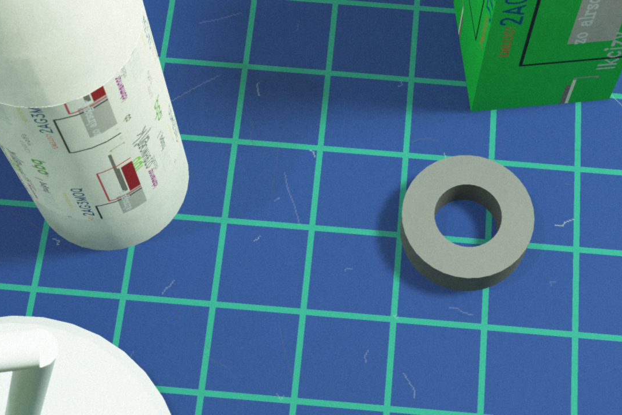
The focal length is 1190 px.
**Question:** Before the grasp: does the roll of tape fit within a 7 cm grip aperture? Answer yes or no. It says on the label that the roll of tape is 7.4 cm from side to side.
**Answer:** No.

